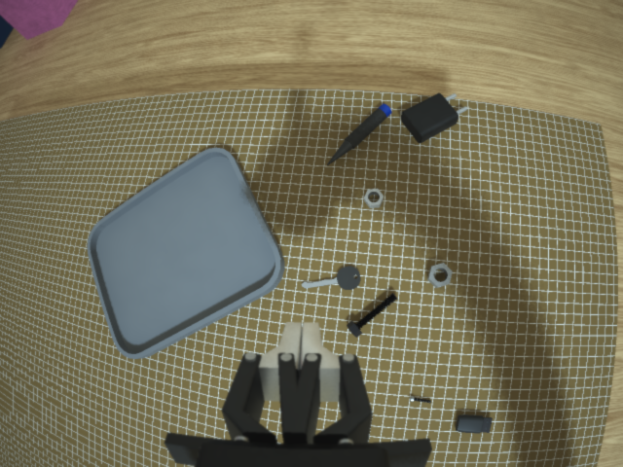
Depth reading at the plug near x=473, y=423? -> That's 26.3 centimeters.
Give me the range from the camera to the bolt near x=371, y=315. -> Estimated at 30.3 centimeters.
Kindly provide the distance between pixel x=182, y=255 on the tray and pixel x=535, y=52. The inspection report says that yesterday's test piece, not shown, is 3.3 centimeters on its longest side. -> Somewhere around 138.7 centimeters.
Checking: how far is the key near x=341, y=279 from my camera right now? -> Looks like 32.1 centimeters.
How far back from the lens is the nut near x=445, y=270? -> About 30.2 centimeters.
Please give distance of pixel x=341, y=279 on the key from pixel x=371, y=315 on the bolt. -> ~4.2 centimeters
